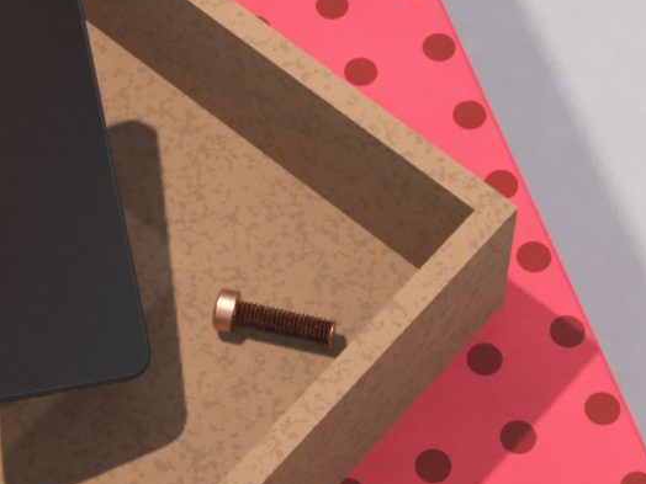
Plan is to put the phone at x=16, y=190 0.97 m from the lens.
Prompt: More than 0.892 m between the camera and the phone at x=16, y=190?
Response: no

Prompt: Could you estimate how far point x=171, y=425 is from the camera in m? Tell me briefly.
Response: Depth: 0.788 m.

